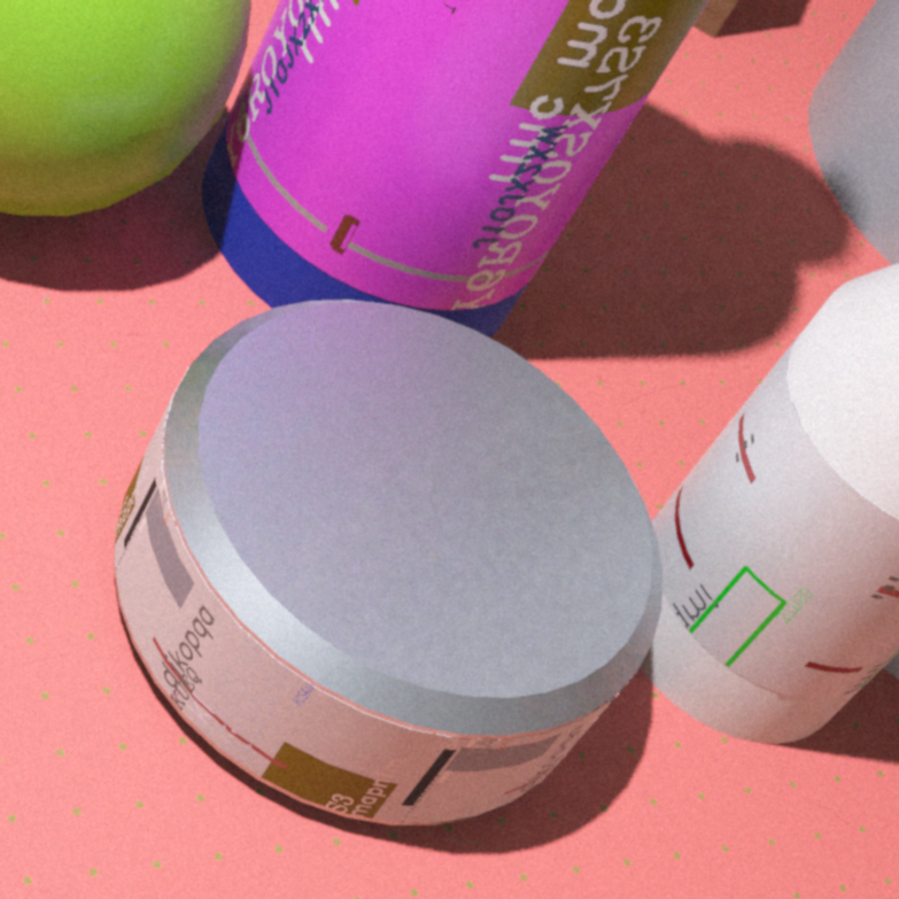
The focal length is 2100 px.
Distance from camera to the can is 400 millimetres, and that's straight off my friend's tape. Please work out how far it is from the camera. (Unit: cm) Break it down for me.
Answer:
Depth ≈ 40.0 cm, as given
No estimate is needed, so the answer is 40.0 cm.
